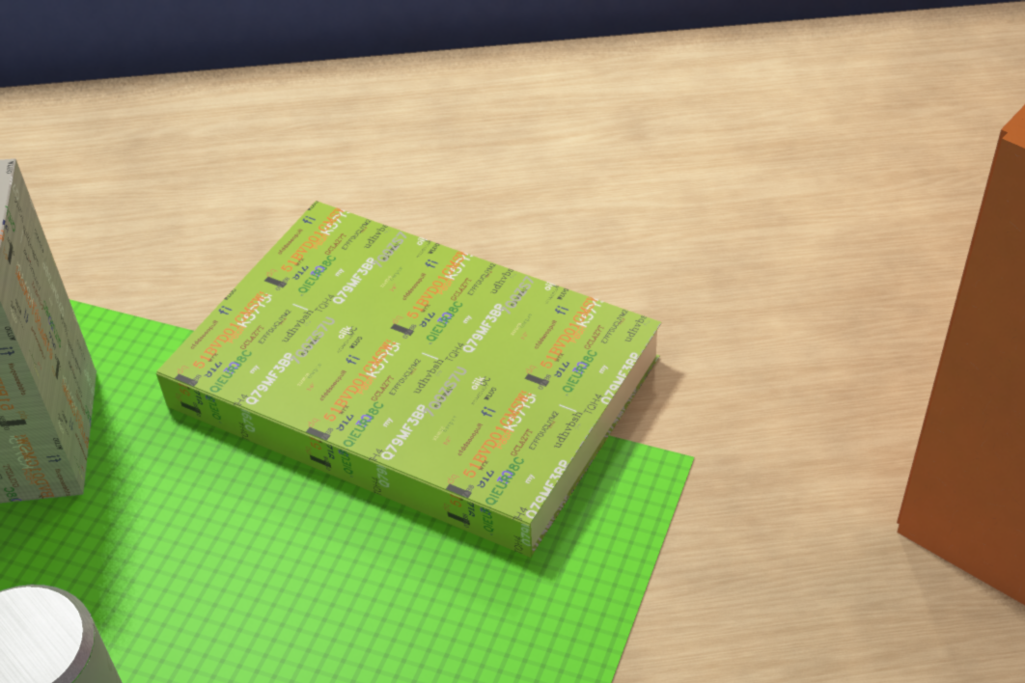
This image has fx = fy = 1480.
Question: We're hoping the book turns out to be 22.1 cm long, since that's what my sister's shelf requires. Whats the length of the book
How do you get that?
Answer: Distance ≈ 88.6 cm
Opposite edges: (233, 289), (603, 443)
Size in the image = √((603 - 233)² + (443 - 289)²) = 401 px
Actual size = distance × size in the image / focal length = 88.6 × 401 / 1480 = 24.0 cm
